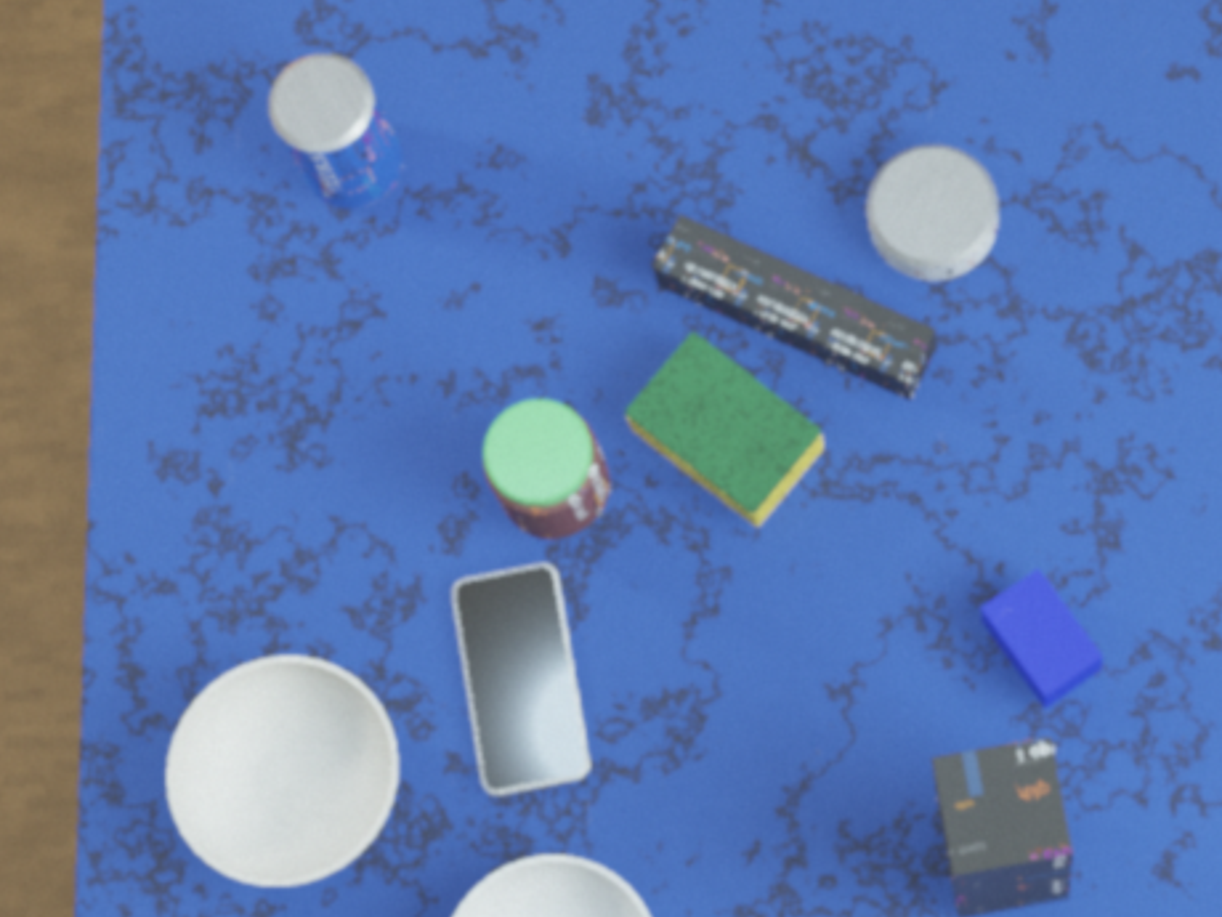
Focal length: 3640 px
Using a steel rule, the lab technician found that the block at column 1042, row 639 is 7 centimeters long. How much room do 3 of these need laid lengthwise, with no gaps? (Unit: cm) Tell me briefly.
That comes to 21 centimeters.
